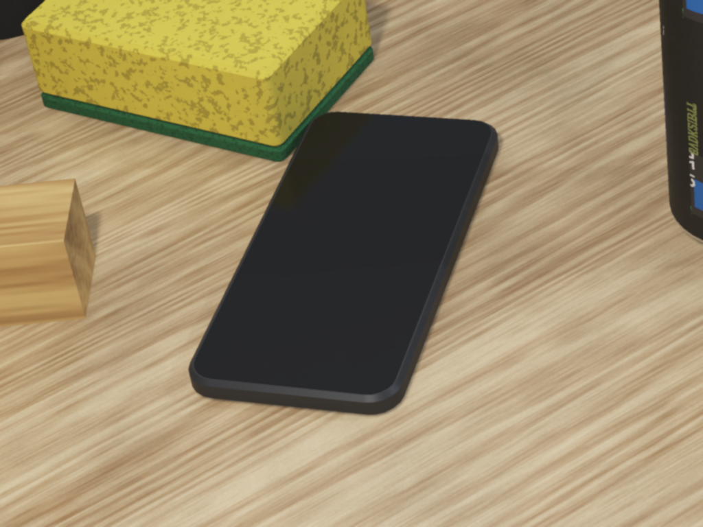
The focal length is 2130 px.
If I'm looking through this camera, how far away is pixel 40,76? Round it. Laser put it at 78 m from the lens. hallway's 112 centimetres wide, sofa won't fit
That 78 m doesn't fit this picture. I'd estimate 78 centimetres.
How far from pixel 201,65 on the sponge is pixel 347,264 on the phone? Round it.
10 centimetres
